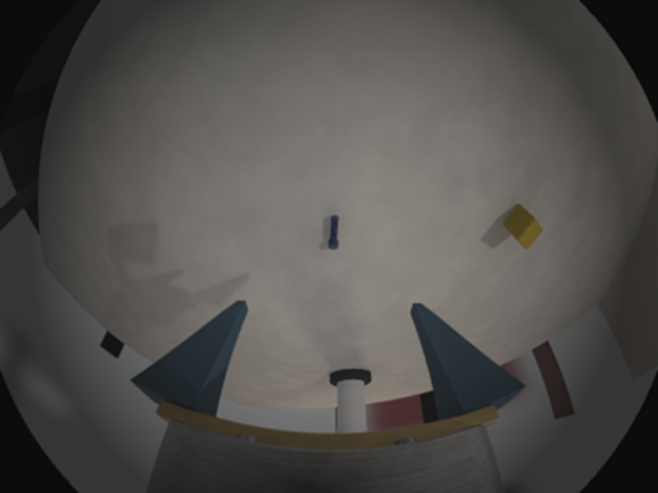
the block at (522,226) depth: 15 centimeters
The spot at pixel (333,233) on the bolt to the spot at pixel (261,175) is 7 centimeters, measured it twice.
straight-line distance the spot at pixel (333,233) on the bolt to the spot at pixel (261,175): 7 centimeters
